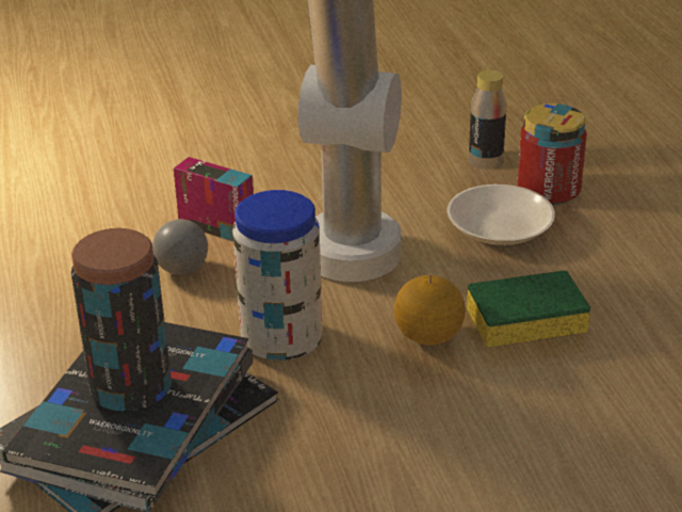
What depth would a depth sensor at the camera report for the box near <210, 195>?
That's 141.3 cm.
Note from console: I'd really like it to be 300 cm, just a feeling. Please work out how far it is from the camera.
Looks like 141.3 cm.
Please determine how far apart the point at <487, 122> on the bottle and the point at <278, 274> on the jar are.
44.1 cm or so.
